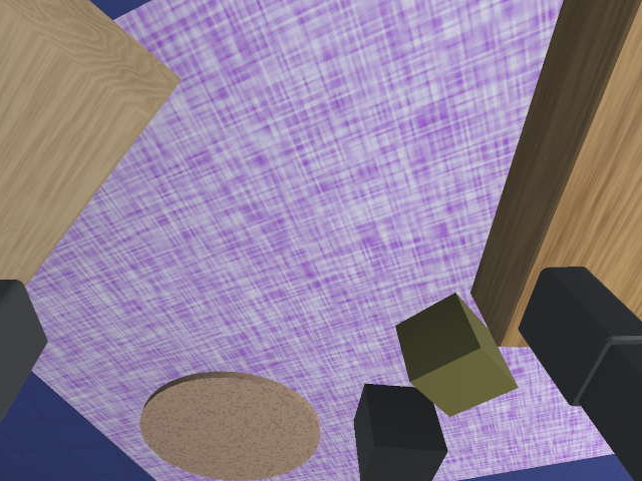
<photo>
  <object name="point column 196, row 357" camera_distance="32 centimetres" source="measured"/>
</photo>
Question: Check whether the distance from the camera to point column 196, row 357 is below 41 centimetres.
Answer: yes

